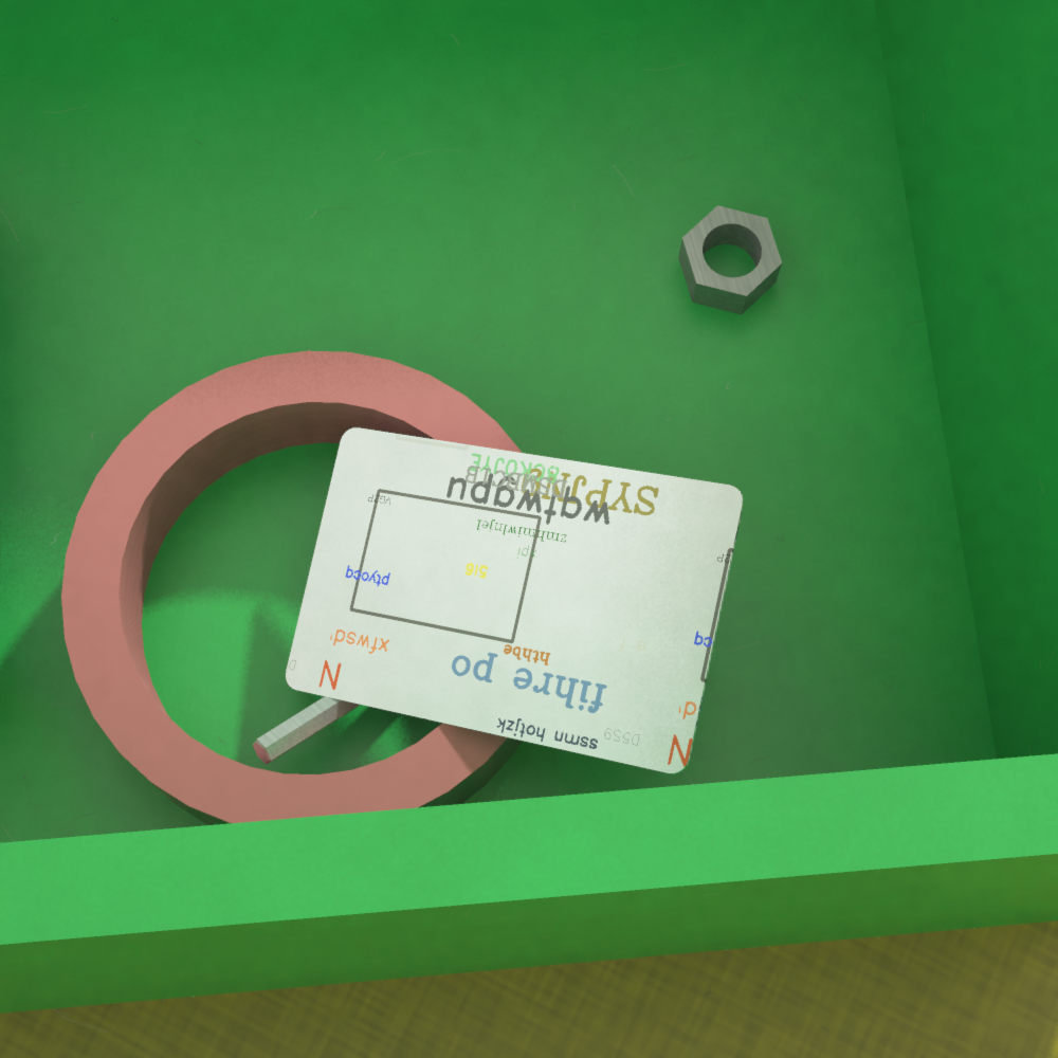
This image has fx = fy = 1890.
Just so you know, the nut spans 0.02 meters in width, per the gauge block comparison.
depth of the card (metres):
0.33
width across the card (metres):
0.05
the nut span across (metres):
0.02
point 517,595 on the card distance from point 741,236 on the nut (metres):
0.1
